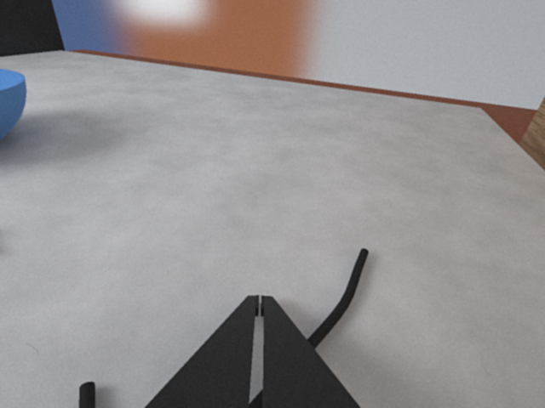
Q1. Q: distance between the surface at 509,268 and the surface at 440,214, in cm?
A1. Roughly 6.1 cm.

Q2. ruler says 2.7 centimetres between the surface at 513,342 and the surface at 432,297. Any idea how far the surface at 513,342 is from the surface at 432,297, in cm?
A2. 2.7 cm, as you mentioned.

